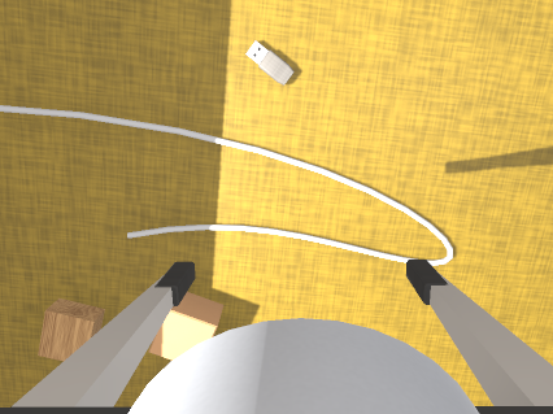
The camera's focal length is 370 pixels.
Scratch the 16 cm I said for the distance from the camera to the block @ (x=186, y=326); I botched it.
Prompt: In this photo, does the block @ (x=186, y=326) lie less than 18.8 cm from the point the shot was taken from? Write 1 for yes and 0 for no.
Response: 0

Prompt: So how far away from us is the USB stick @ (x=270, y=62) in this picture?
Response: 26.7 cm

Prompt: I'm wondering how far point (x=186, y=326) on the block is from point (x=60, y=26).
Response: 23.8 cm

